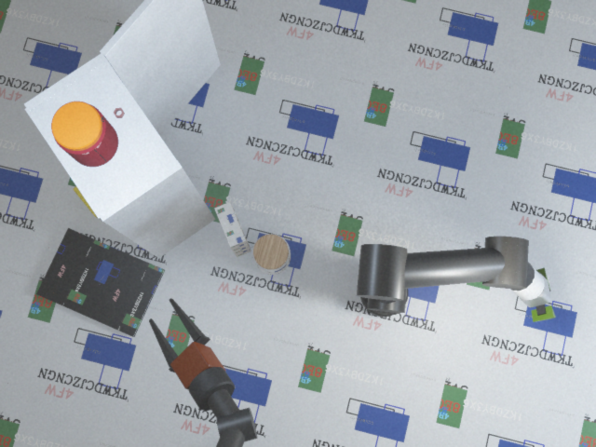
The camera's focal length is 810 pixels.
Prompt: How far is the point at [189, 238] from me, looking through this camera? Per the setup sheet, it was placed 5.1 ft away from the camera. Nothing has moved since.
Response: 5.1 ft

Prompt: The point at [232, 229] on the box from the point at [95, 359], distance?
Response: 1.2 ft

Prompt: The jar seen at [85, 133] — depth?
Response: 3.4 ft

